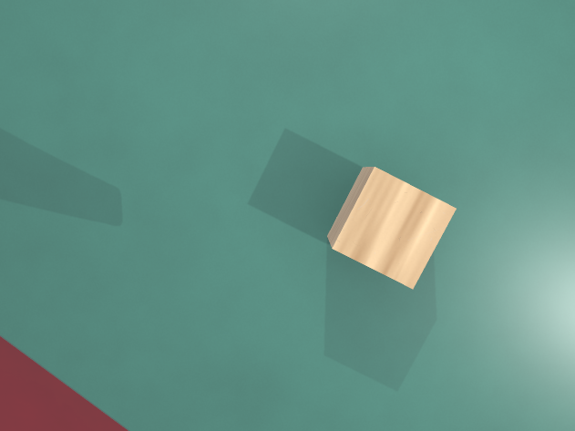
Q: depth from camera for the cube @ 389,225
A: 19.4 cm.
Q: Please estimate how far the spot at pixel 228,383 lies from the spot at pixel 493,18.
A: 21.5 cm.
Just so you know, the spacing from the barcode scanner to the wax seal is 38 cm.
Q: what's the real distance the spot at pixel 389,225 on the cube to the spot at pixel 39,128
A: 16.9 cm.
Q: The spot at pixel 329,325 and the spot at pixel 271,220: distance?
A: 5.9 cm.
